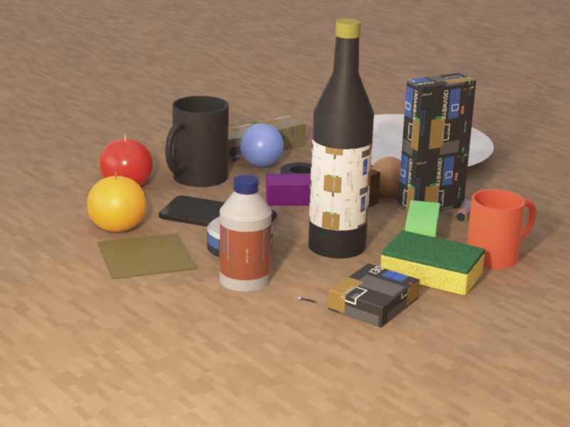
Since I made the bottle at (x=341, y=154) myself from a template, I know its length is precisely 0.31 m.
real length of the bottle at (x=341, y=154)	0.31 m
